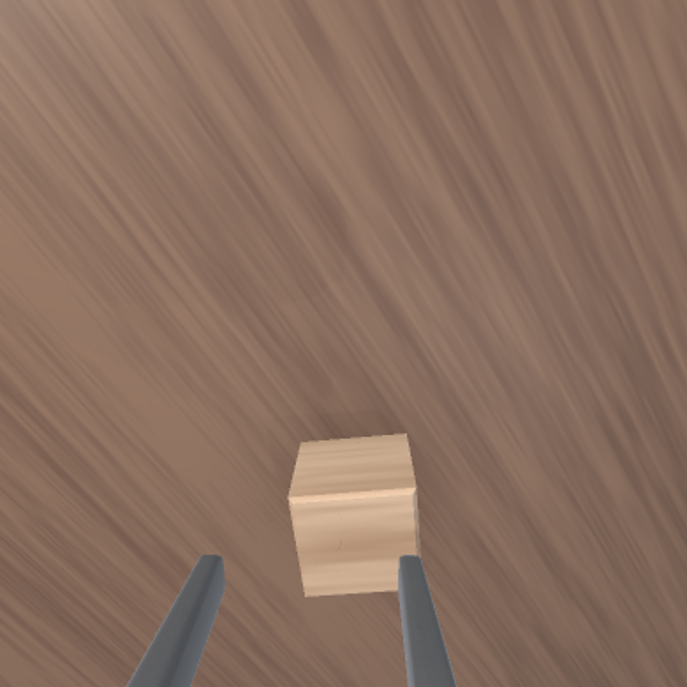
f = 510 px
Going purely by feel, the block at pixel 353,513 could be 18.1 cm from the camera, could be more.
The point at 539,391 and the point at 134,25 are 14.8 cm apart.
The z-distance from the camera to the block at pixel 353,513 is 13.3 cm.
